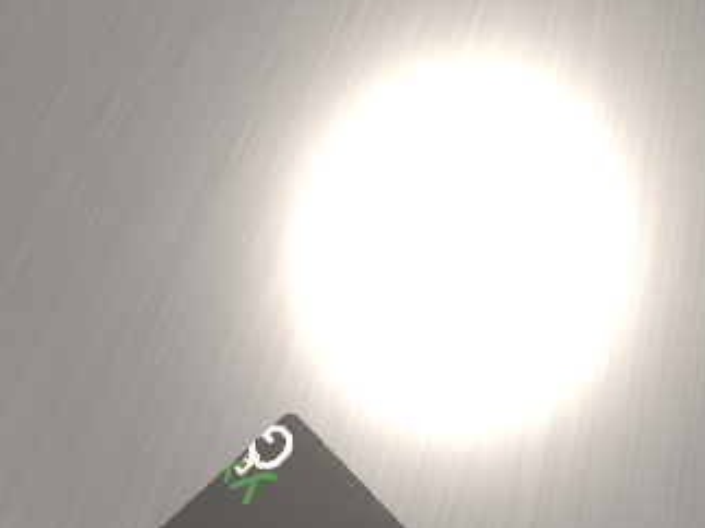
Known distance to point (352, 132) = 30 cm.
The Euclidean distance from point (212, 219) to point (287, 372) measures 6.3 cm.
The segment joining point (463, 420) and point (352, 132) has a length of 11.2 cm.
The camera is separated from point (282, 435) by 24.6 cm.
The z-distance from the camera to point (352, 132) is 30 cm.
